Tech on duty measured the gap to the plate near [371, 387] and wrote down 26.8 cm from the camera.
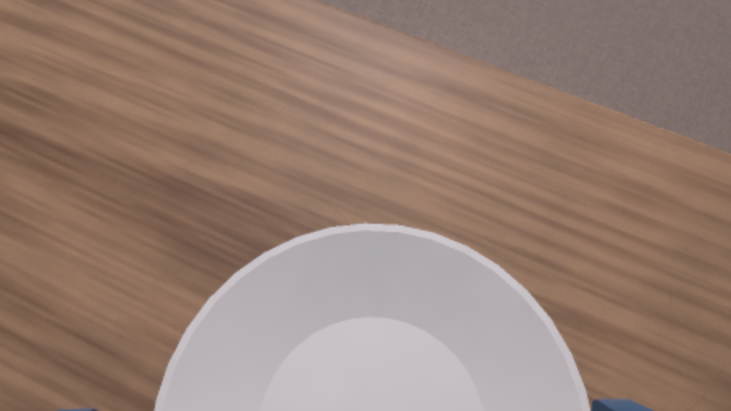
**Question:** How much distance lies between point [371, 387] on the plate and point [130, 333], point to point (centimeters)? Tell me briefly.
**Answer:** Straight line: 12.9 cm.

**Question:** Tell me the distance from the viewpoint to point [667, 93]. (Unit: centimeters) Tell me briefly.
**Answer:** 147.8 cm from the camera.

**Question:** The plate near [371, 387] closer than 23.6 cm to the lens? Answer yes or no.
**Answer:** No

